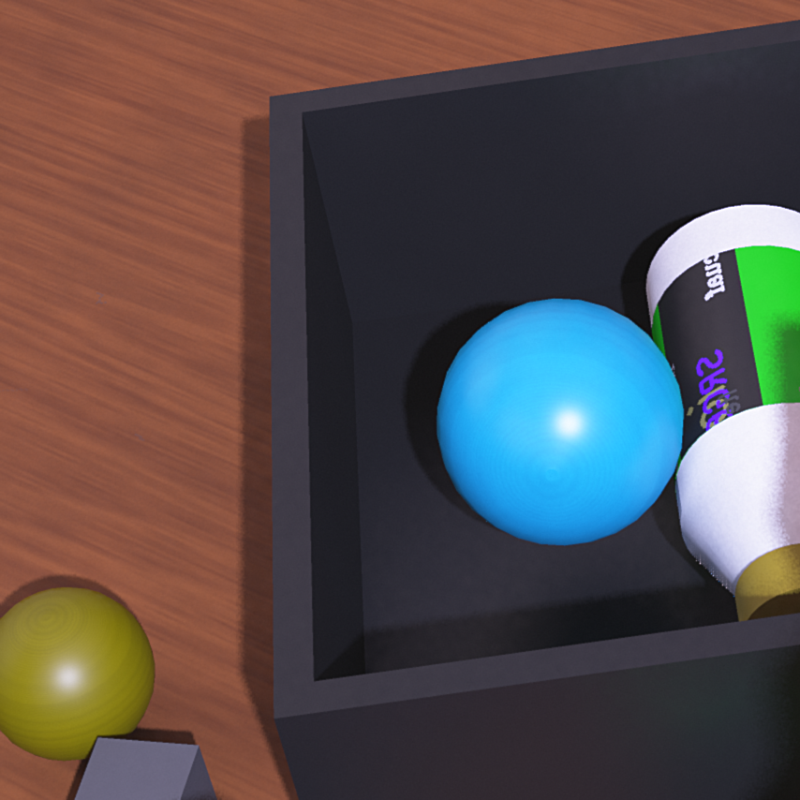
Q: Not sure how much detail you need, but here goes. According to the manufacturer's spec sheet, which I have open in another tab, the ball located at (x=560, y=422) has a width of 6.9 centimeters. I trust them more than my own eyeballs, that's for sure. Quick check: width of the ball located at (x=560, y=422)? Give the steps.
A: Physical size ≈ 6.9 cm (your figure)
Answer: 6.9 cm
